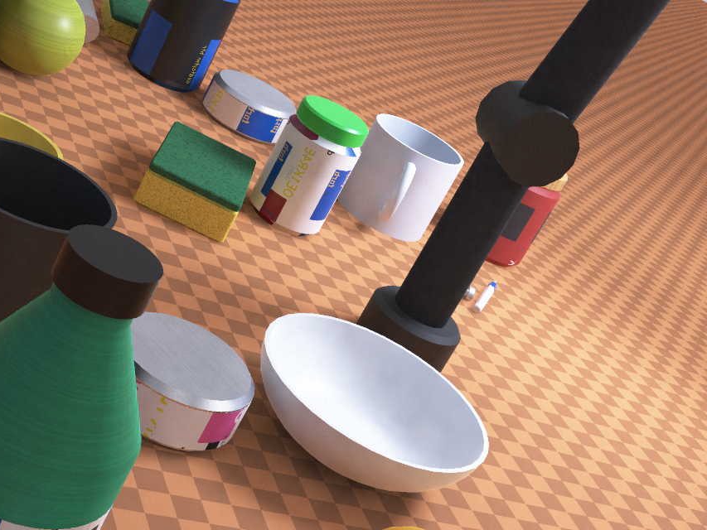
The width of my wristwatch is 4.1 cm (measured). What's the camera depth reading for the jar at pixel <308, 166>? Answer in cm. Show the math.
Physical size ≈ 10.7 cm
Endpoints: (276, 227), (340, 106)
Size in the image = sqrt((340 - 276)^2 + (227 - 106)^2) = 137 px
Focal length ≈ 1270 px
Depth = focal length * physical size / size in the image = 1270 * 10.7 / 137 = 99.2 cm
